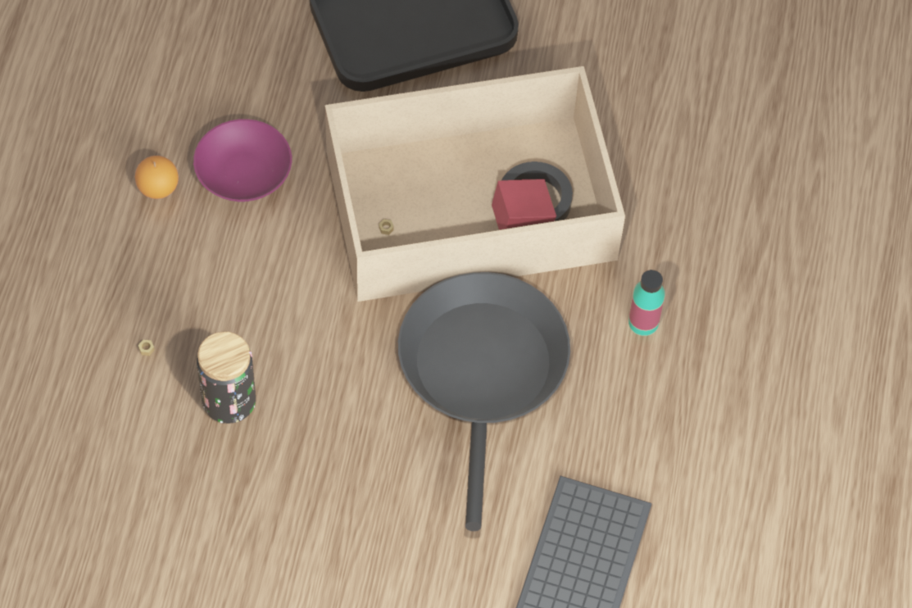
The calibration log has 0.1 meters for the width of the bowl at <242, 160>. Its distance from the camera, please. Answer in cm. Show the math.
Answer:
Actual size ≈ 10.0 cm (from the question)
Edge pixels: (193, 160), (291, 160)
Size in the image = 291 − 193 = 98 px
Focal length ≈ 2410 px
Depth = focal length × actual size ÷ size in the image = 2410 × 10.0 ÷ 98 = 245.9 cm
